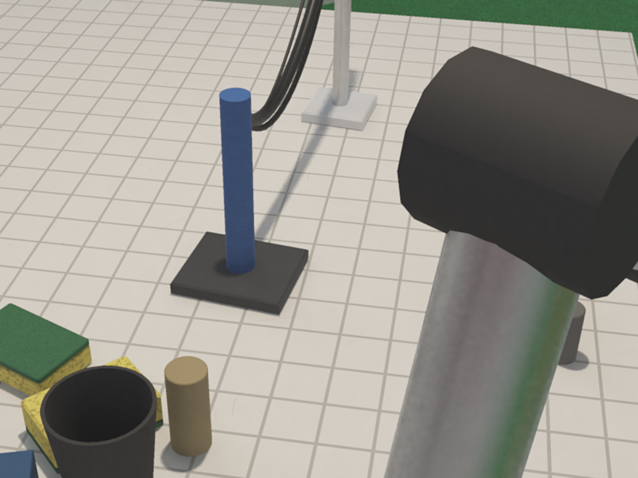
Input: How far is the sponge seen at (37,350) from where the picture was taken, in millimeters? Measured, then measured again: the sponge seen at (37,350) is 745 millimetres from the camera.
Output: 745
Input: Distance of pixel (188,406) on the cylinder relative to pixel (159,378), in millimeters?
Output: 97
